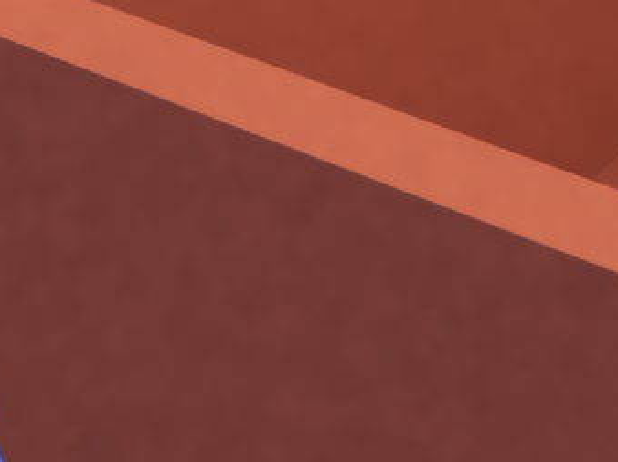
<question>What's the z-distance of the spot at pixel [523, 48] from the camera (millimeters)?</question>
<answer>About 503mm.</answer>
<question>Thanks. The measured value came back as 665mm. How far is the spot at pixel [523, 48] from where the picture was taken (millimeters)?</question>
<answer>665mm.</answer>
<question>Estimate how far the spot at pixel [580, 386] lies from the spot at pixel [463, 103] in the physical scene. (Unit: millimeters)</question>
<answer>About 218mm.</answer>
